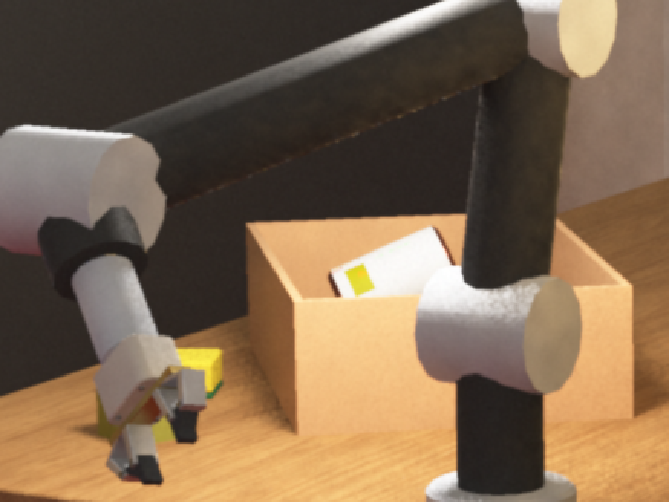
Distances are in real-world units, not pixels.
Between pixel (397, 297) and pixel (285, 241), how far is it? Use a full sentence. The Euclidean distance from pixel (285, 241) to pixel (397, 297) measures 0.4 meters.
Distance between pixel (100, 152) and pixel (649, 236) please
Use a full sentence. Measured point to point, pixel (100, 152) and pixel (649, 236) are 1.63 meters apart.
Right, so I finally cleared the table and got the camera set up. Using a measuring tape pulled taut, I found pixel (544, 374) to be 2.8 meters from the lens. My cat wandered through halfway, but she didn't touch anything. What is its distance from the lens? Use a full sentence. The distance between the lens and pixel (544, 374) is 2.8 meters.
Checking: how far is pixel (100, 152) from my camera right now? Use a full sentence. The camera sees pixel (100, 152) at a depth of 2.56 meters.
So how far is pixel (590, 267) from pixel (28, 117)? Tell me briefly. Straight-line distance, pixel (590, 267) to pixel (28, 117): 0.7 meters.
